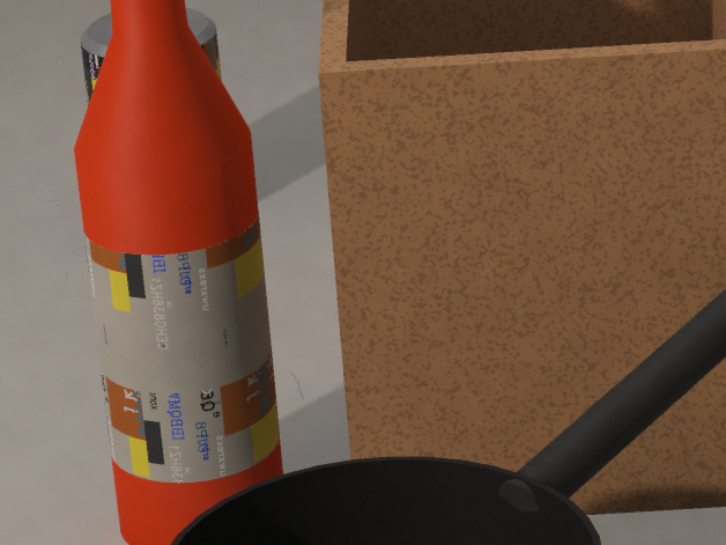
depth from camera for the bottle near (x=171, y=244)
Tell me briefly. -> Roughly 1.29 meters from the viewpoint.
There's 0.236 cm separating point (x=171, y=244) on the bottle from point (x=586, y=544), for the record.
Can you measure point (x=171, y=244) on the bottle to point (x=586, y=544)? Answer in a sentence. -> Roughly 0.236 meters. The 0.236 cm figure must have the wrong number or unit.
